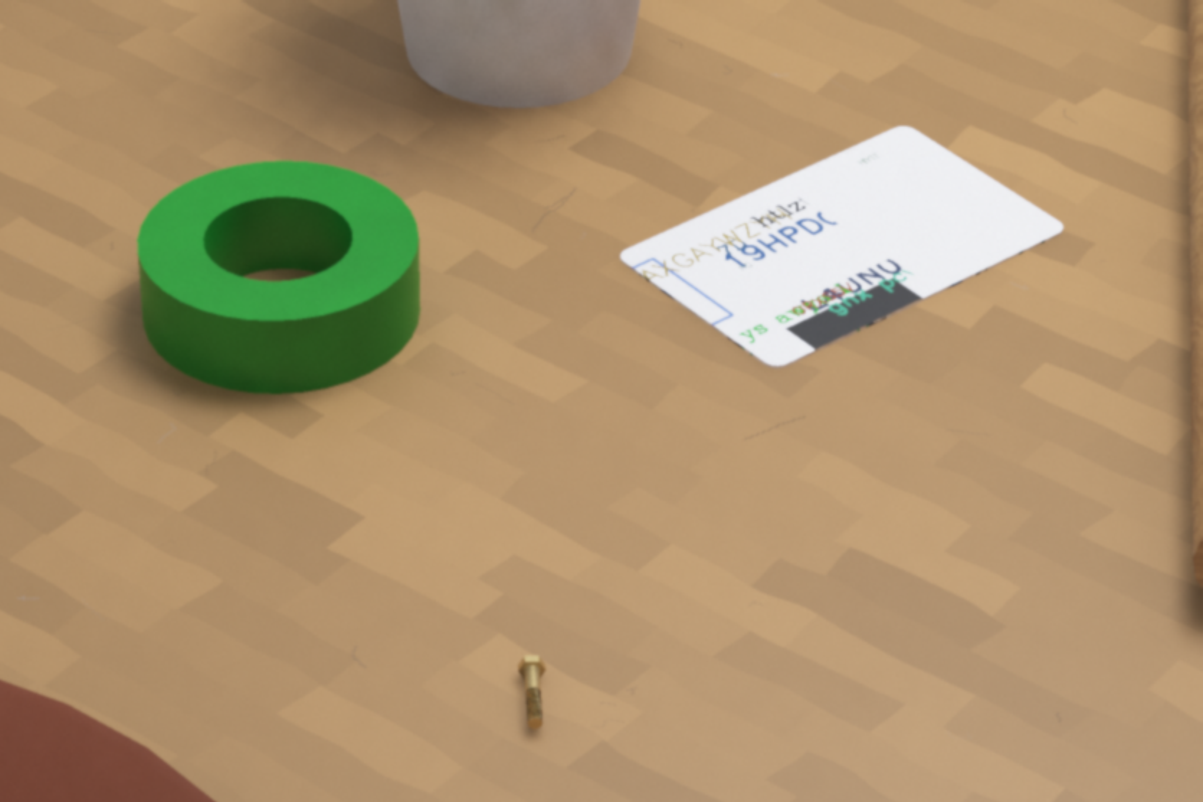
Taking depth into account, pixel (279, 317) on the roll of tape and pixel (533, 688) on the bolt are 4.5 inches apart.
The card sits 33.9 inches from the camera.
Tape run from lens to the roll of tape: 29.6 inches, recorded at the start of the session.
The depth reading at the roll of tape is 29.6 inches.
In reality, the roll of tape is 2.2 inches wide.
